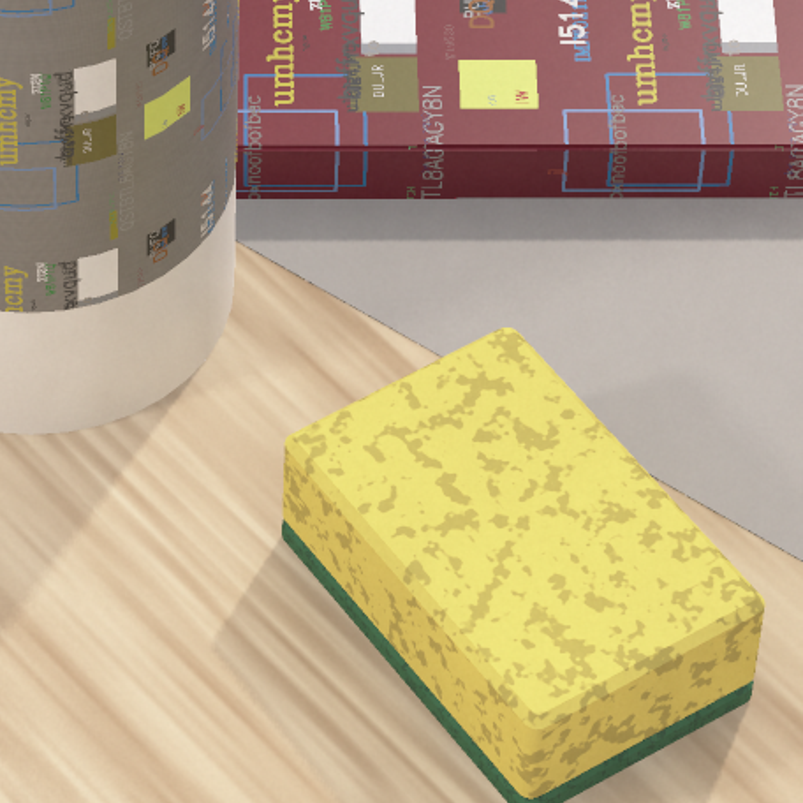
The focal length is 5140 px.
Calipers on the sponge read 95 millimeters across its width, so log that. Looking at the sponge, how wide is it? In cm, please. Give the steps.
True span = 9.5 cm (from the question)
Answer: 9.5 cm
